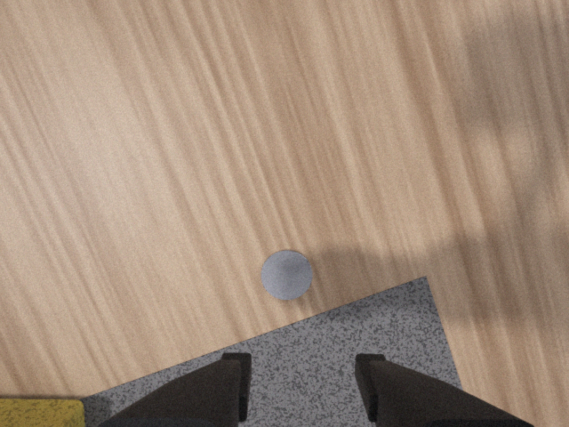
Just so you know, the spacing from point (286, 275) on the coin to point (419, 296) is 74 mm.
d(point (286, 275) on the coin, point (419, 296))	74 mm.
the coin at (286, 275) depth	227 mm.
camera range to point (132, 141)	214 mm.
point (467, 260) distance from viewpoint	230 mm.
